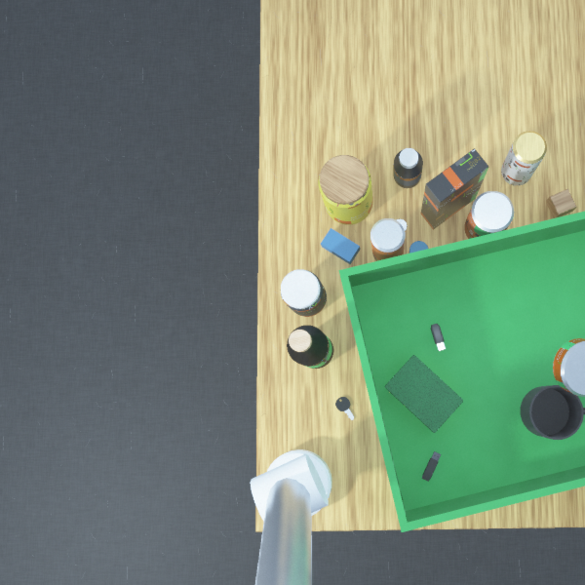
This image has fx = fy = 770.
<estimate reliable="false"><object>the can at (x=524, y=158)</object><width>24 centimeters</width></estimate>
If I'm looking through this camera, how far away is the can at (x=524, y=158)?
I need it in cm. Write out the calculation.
Real size ≈ 5.0 cm
Edge pixels: (509, 151), (537, 165)
Apparent size = √((537 - 509)² + (165 - 151)²) = 31 px
Distance from the camera = focal length · real size / apparent size = 770 · 5.0 / 31 = 124.2 cm
